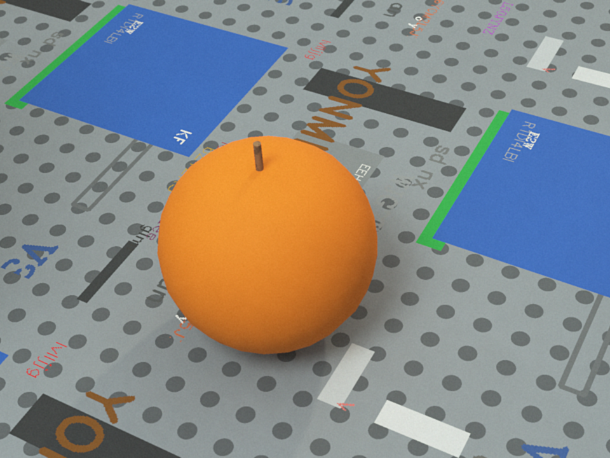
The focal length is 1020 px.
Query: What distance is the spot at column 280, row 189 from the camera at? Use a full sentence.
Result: Measured from the camera, the spot at column 280, row 189 is 12.1 inches away.
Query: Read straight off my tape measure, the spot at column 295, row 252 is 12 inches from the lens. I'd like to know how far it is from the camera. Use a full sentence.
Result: The distance from the camera to the spot at column 295, row 252 is 12 inches.
